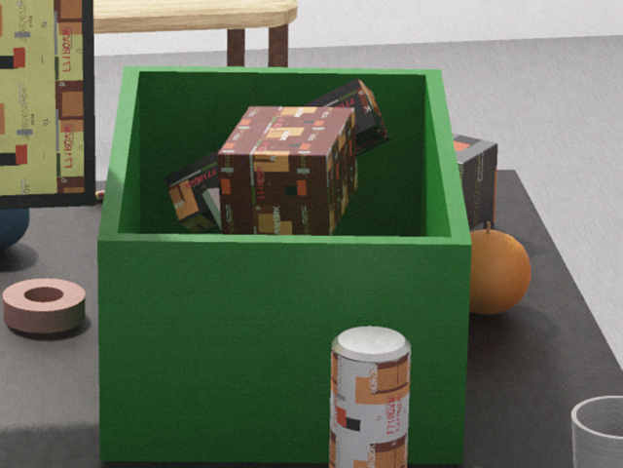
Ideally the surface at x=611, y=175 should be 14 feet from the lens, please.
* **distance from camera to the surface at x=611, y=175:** 15 feet
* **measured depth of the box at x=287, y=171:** 6.9 feet
